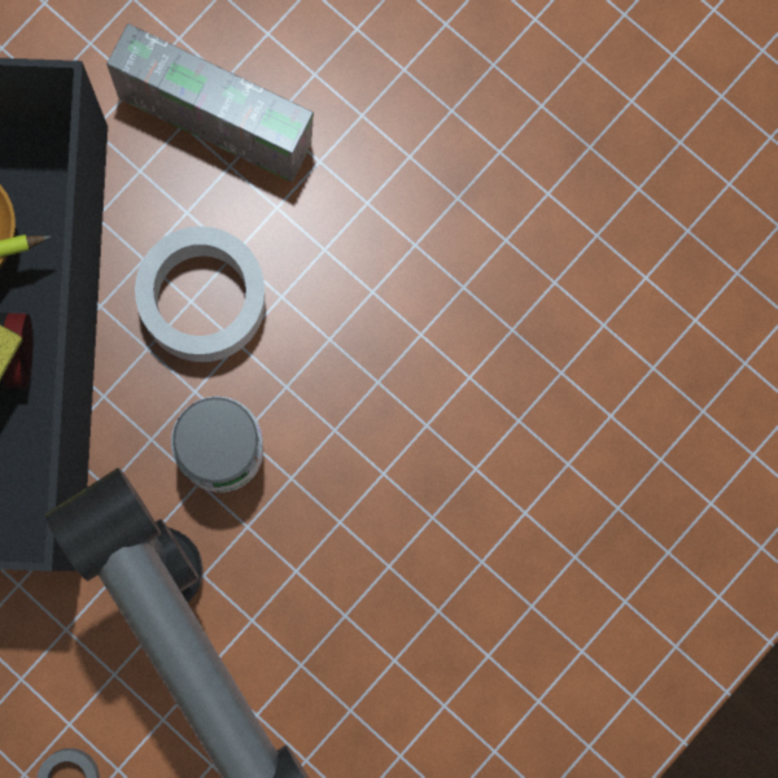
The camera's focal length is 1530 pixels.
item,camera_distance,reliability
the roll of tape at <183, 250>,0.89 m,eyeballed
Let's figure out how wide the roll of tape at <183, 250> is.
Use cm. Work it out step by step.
Depth ≈ 124.5 cm
Edges: (144, 322), (258, 265)
Size in the image = √((258 - 144)² + (322 - 265)²) = 127 px
True size = depth · size in the image / focal length = 124.5 · 127 / 1530 = 10.3 cm
